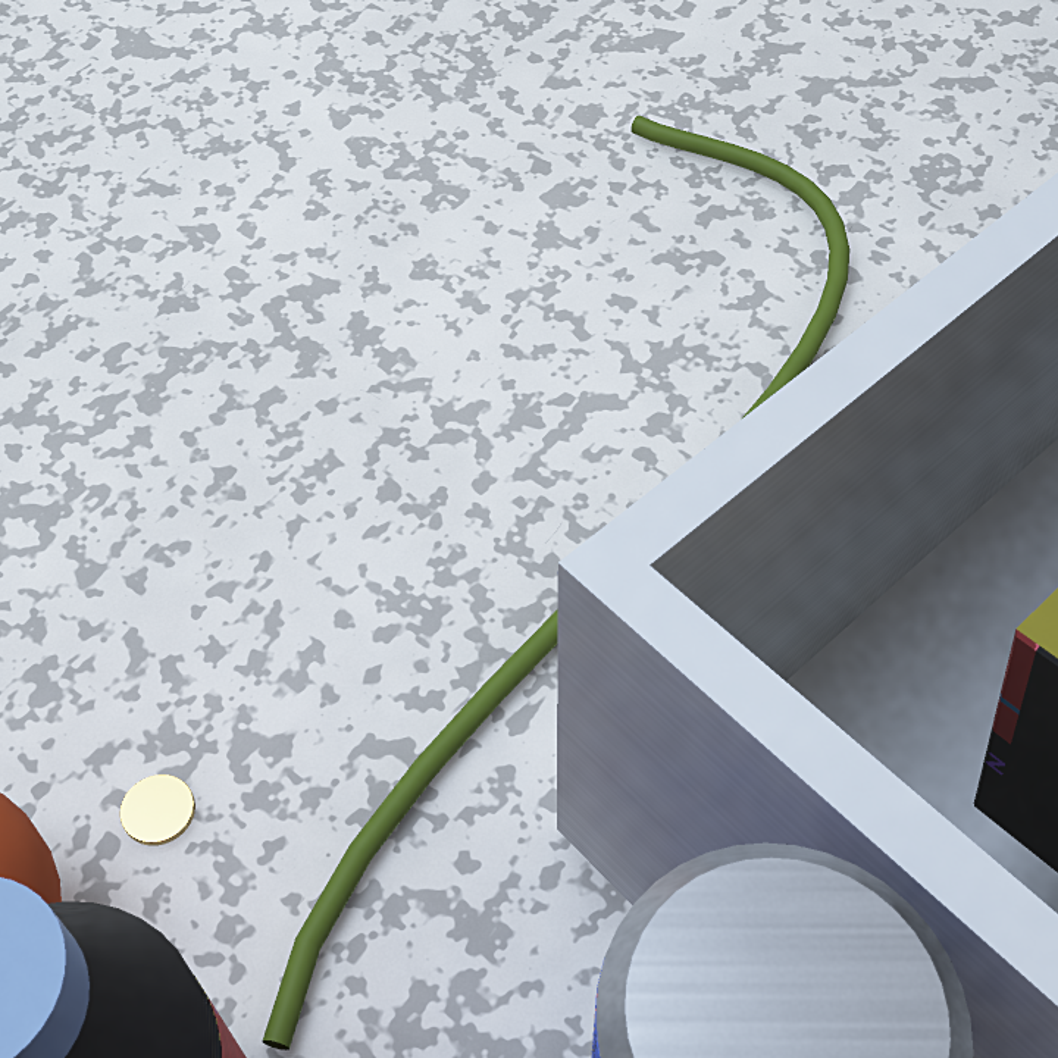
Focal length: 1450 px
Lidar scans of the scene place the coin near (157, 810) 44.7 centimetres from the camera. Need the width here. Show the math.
Depth: about 44.7 cm, as given
Opposite edges: (123, 827), (192, 792)
Span in pixels = sqrt((192 - 123)^2 + (827 - 792)^2) = 77 px
True span = depth * span in pixels / focal length = 44.7 * 77 / 1450 = 2.4 cm
